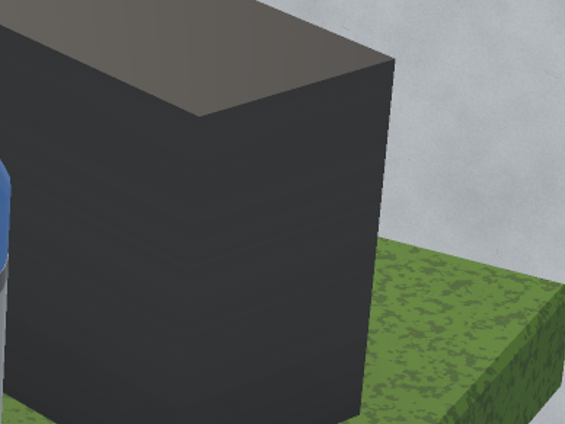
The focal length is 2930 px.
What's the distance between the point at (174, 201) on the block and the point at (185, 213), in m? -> 0.004
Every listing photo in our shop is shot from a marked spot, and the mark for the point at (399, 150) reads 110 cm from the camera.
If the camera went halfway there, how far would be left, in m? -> 0.55
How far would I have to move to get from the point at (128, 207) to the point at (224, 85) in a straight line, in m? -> 0.033
